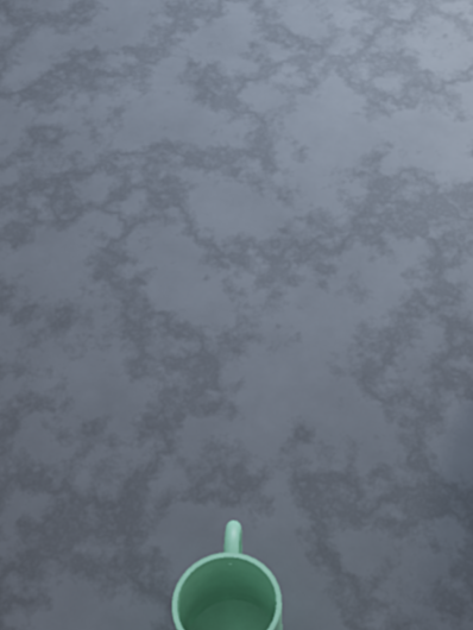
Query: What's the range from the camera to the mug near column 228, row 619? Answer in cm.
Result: 77.6cm.
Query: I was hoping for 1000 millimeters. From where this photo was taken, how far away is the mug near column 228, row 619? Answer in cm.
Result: 77.6cm.
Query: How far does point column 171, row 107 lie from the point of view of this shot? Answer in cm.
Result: 109.3cm.
